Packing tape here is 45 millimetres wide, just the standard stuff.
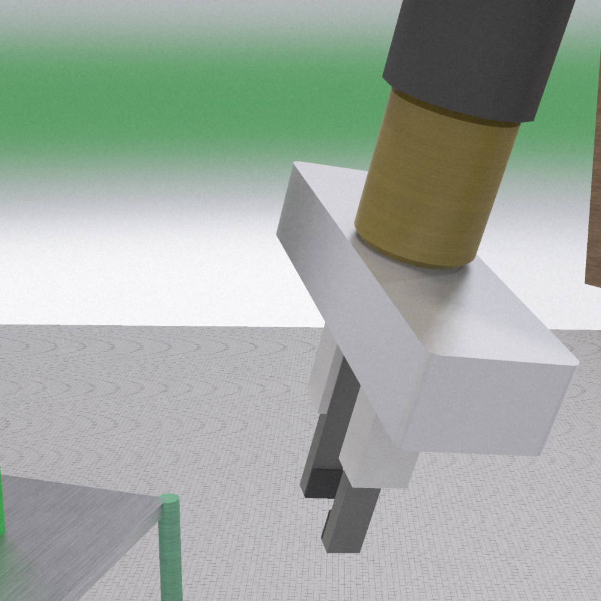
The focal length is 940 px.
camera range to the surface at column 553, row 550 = 2527 millimetres
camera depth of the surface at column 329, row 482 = 398 millimetres
